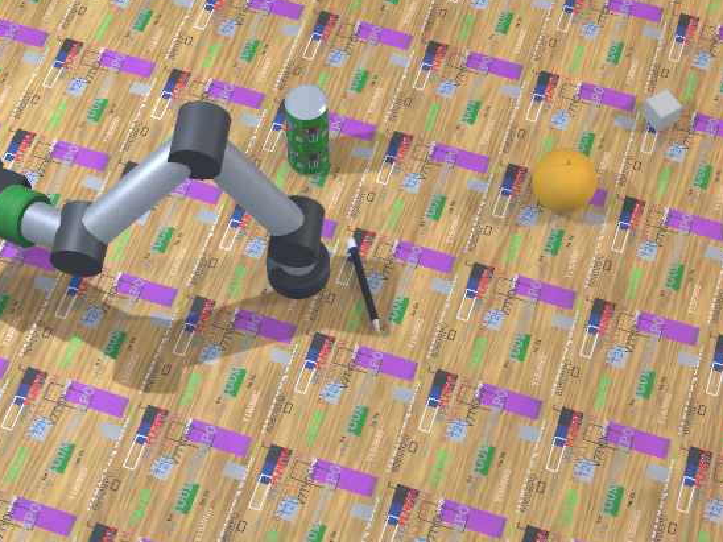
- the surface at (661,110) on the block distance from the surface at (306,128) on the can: 47 centimetres.
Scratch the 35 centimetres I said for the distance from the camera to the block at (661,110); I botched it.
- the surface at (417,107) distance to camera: 210 centimetres.
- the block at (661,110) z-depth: 206 centimetres.
